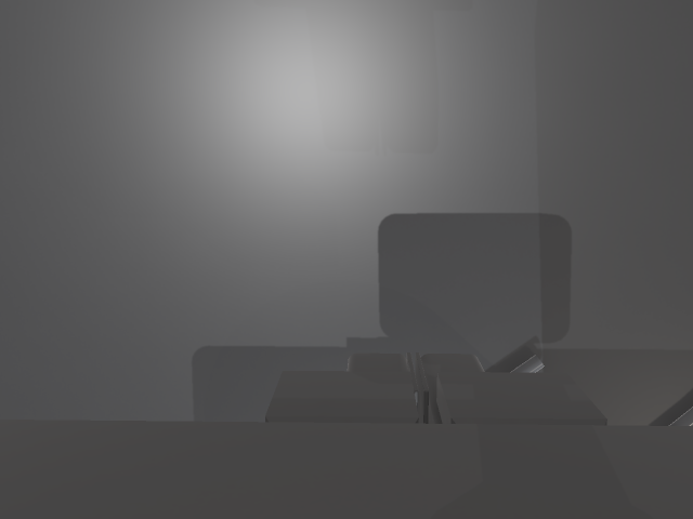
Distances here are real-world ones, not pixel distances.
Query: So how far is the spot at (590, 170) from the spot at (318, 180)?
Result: 3 inches
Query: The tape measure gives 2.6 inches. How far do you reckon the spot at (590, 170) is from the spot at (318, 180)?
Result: 2.6 inches
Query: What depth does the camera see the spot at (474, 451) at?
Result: 2.4 inches
